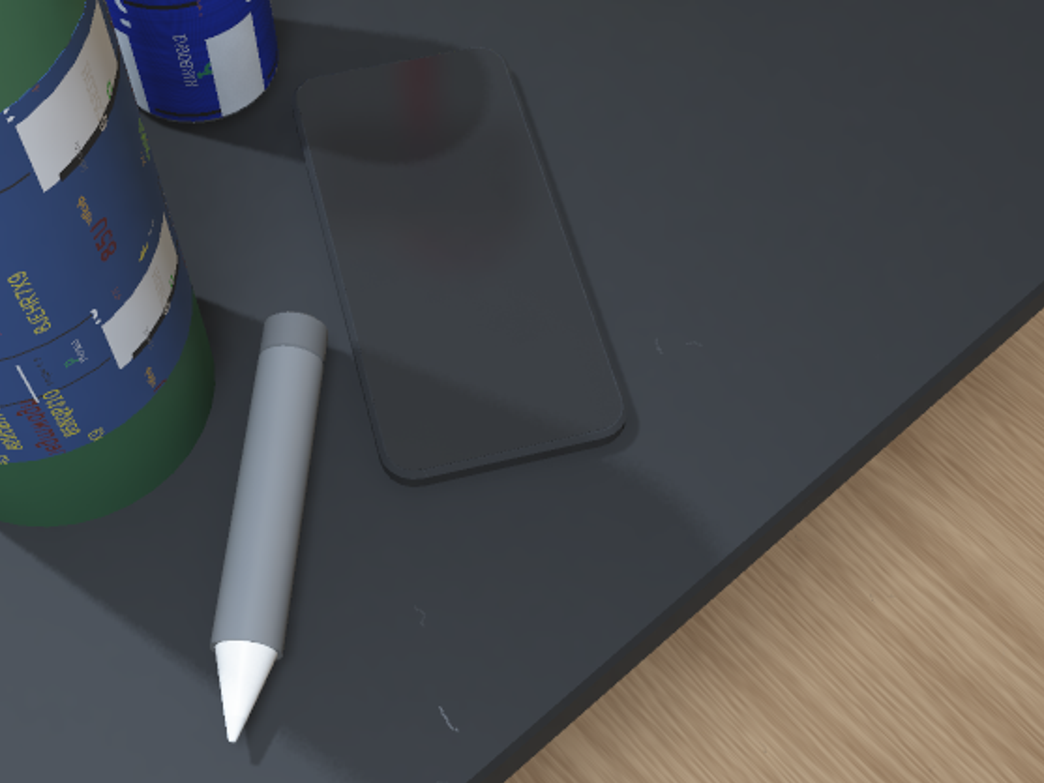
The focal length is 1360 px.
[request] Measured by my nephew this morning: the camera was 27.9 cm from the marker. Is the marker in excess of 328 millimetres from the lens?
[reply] No
